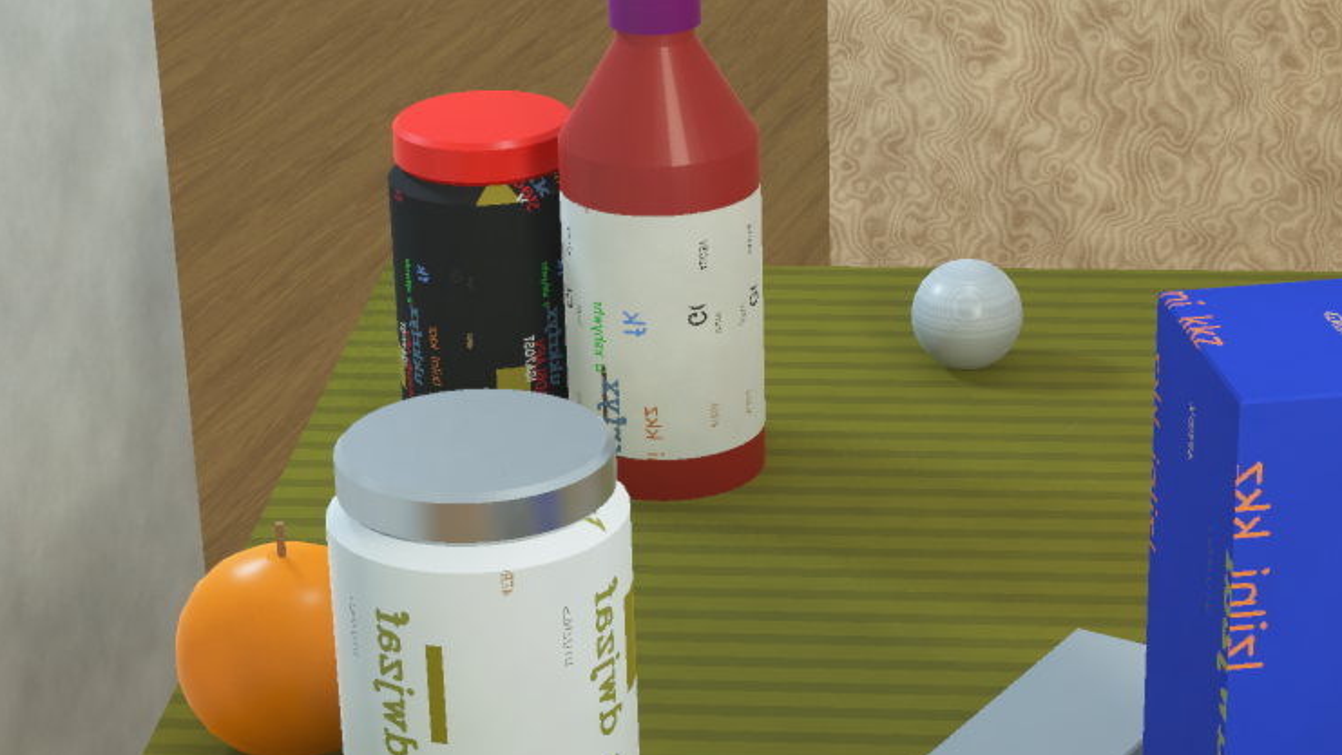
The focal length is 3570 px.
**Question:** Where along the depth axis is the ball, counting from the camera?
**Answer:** 126.5 cm

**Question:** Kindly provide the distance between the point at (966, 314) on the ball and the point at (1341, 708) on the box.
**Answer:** 49.8 cm

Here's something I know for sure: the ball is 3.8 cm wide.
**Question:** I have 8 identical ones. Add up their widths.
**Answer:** 30.4 cm

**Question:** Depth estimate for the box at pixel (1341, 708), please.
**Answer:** 78.7 cm

